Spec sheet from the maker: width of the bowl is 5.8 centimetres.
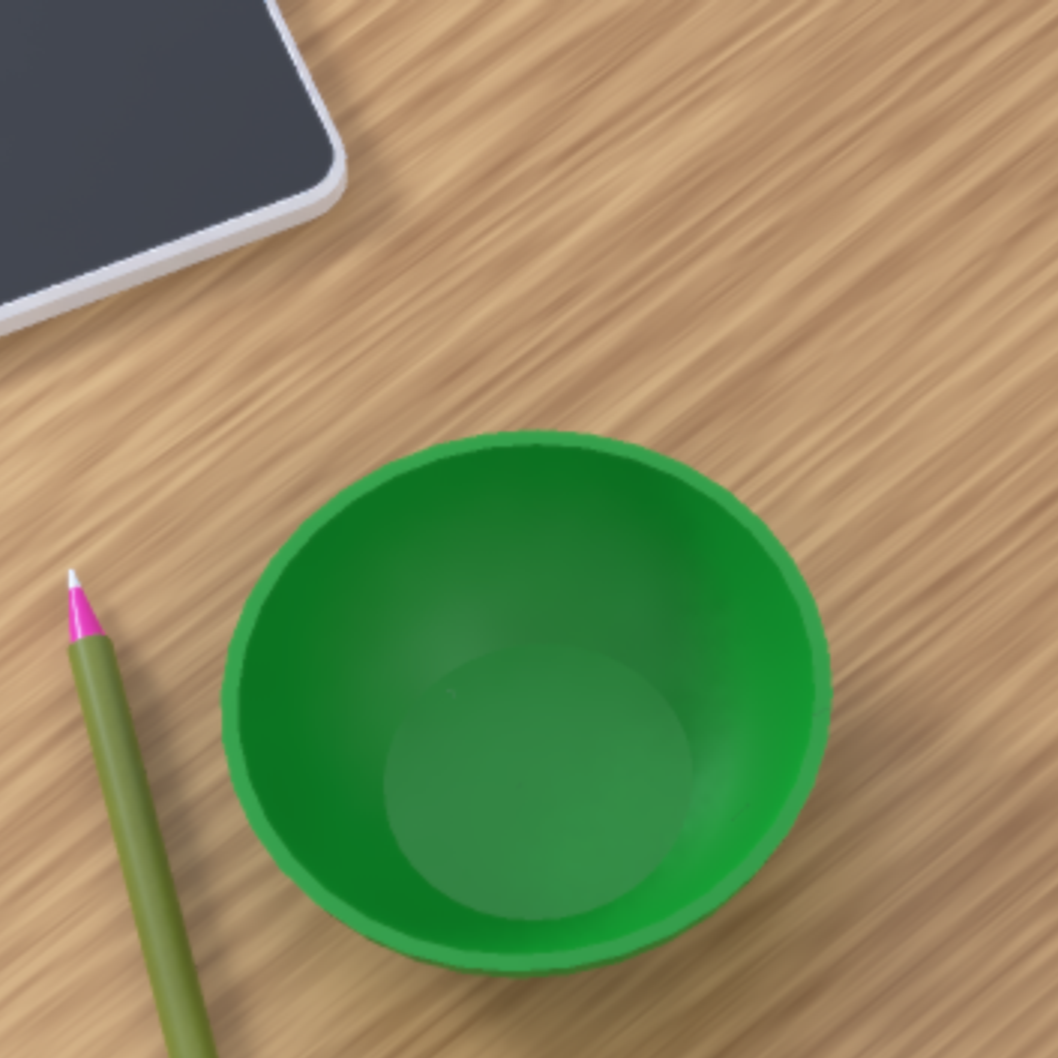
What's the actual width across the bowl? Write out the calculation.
True size ≈ 5.8 cm, as given
There's nothing to calculate: the width is 5.8 cm.
